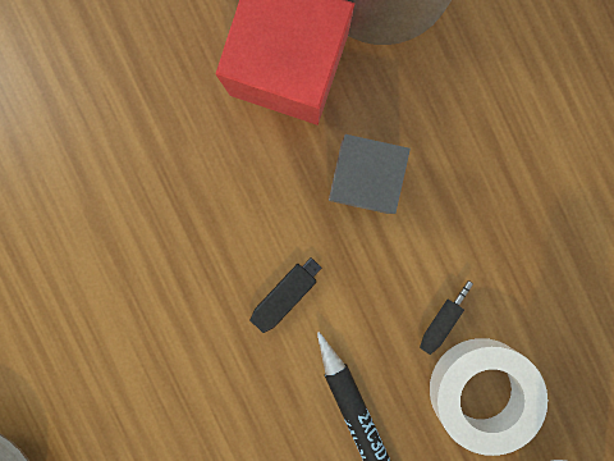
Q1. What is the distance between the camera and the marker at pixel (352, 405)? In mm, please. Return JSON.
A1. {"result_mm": 294}

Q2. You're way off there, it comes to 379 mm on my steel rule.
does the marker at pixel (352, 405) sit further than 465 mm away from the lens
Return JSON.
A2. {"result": false}

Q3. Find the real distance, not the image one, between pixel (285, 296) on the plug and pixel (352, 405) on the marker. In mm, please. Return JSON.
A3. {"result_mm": 84}

